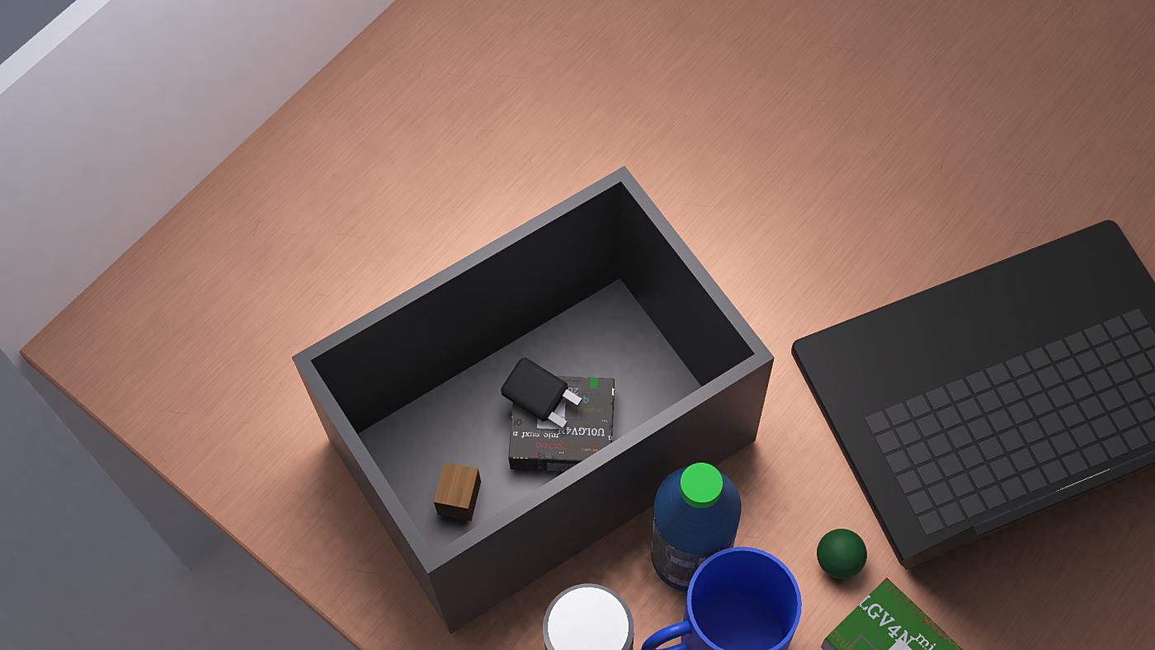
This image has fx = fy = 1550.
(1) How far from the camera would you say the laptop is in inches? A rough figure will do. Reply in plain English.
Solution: The depth of the laptop is 51 inches.
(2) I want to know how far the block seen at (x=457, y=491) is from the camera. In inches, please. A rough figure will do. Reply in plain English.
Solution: The block seen at (x=457, y=491) is at a depth of 49 inches.
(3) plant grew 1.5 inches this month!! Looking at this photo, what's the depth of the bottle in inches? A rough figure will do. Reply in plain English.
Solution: The camera is separated from the bottle by 44 inches.
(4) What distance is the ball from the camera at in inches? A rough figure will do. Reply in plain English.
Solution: The scene depth at the ball is 48 inches.
